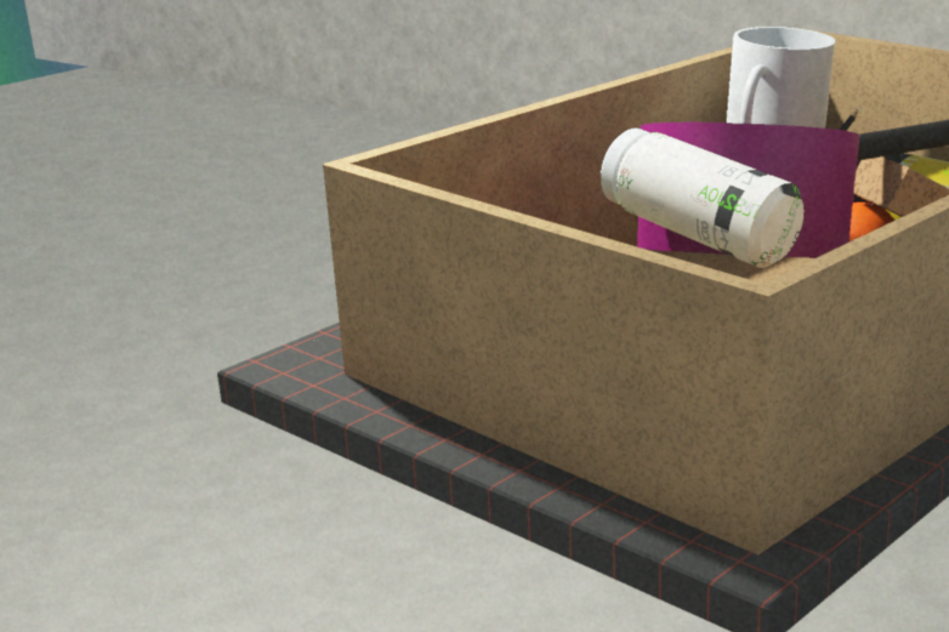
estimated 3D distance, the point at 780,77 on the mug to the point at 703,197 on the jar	31.4 cm
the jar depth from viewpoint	96.7 cm
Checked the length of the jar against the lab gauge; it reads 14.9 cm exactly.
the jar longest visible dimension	14.9 cm
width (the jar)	5.9 cm
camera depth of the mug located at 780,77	122.9 cm
